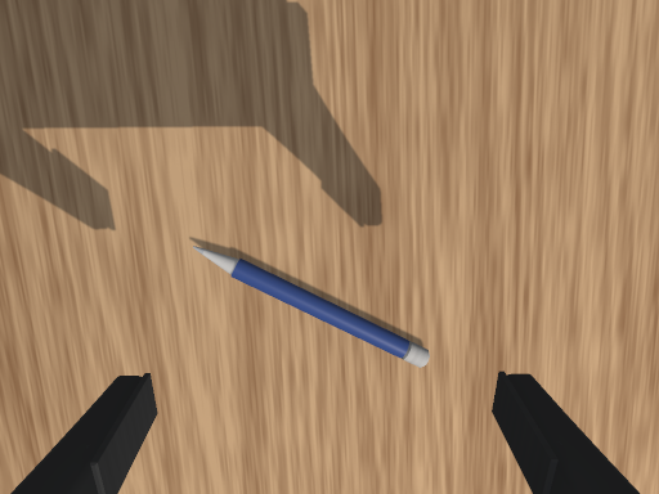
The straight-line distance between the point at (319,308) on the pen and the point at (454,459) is 8.3 centimetres.
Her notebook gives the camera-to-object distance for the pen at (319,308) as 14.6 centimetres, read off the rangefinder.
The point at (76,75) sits 13.6 centimetres from the camera.
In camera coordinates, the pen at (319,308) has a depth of 14.6 centimetres.
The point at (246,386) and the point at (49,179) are 9.7 centimetres apart.
